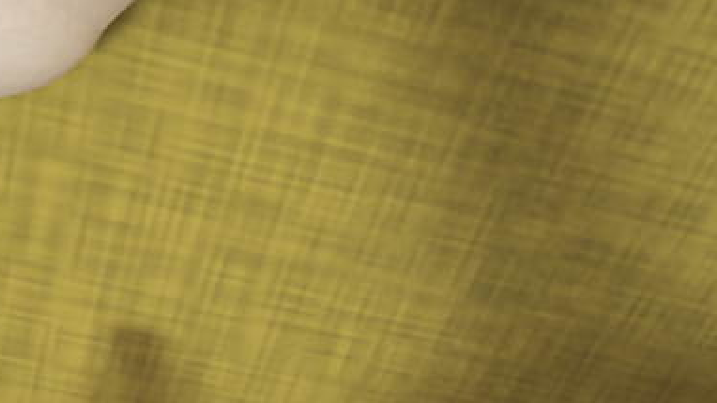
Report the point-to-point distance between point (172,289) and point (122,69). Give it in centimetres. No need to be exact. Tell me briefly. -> That's roughly 3 centimetres.
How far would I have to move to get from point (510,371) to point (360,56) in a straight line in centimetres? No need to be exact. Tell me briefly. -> Estimated: 5 centimetres.
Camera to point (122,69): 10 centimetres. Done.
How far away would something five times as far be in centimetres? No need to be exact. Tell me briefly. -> That comes to 50 centimetres.
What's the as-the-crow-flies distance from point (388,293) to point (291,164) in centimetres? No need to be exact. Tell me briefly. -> I get 2 centimetres.
